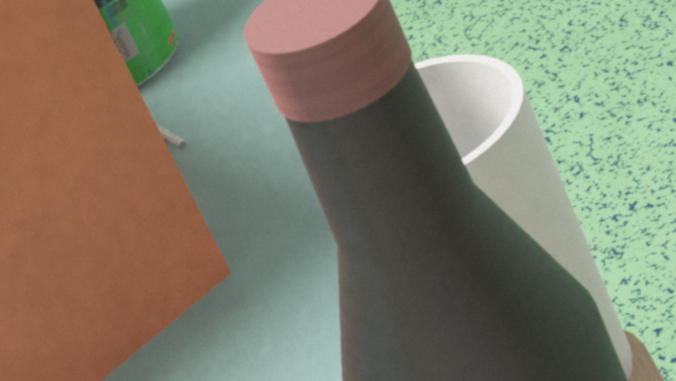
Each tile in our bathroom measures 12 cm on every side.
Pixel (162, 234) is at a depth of 99.3 cm.
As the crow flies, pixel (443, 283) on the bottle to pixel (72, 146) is 47.2 cm.
